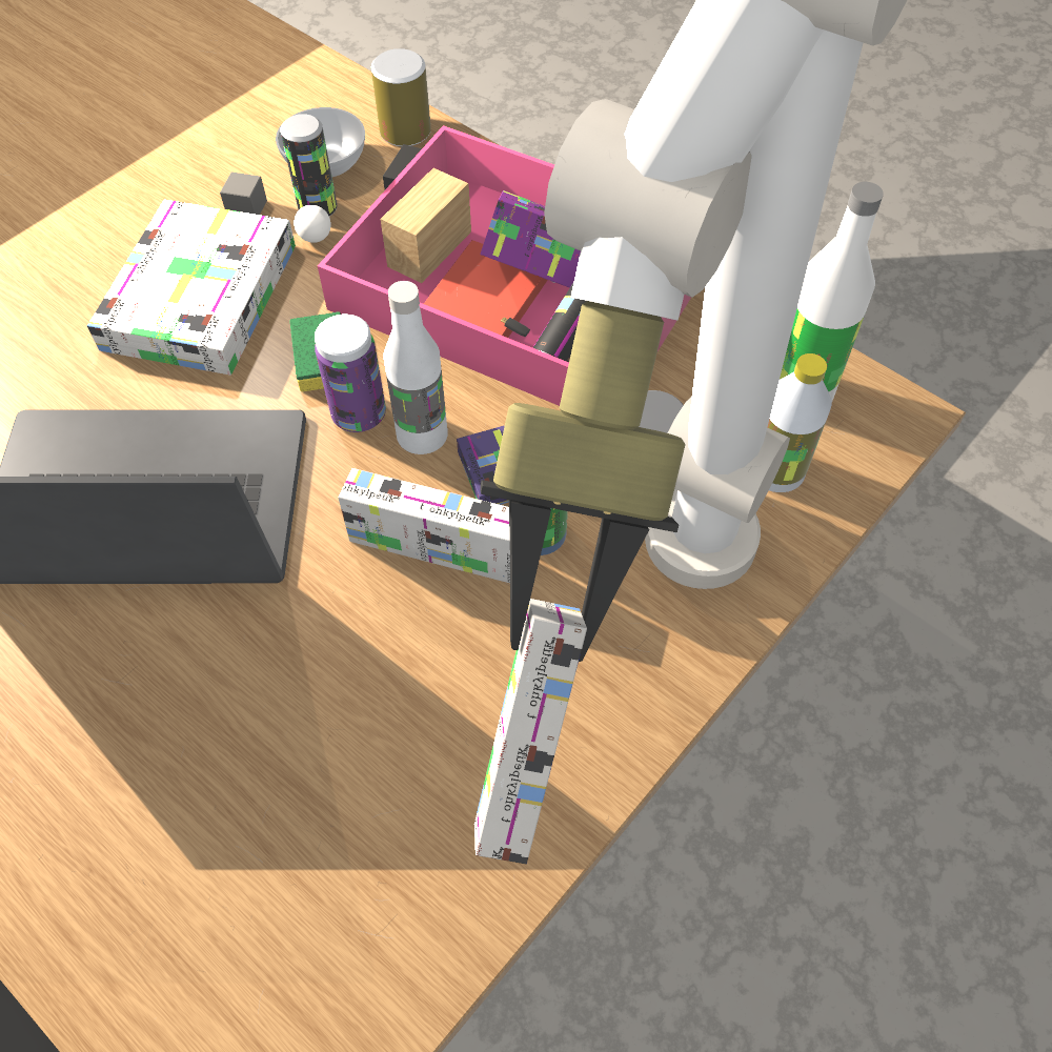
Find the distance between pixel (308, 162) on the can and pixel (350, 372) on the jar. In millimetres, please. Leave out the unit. 371
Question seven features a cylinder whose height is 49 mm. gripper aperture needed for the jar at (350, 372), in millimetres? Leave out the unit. 63
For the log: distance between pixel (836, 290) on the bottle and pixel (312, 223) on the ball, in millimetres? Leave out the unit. 679
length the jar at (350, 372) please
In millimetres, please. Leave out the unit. 140
